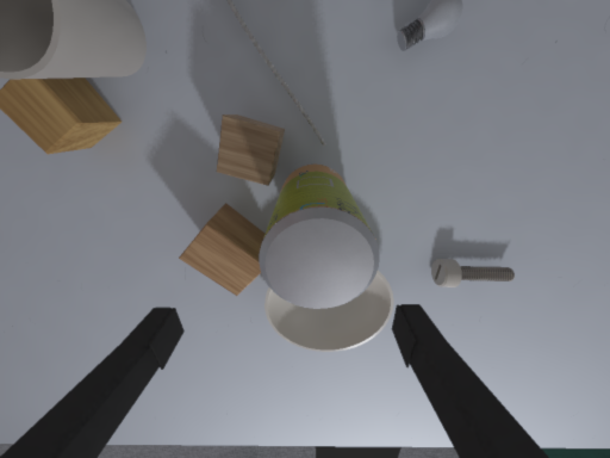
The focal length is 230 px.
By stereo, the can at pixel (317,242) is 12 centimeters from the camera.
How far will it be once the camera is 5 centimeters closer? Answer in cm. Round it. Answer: 7 centimeters
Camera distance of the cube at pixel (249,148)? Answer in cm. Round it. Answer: 18 centimeters
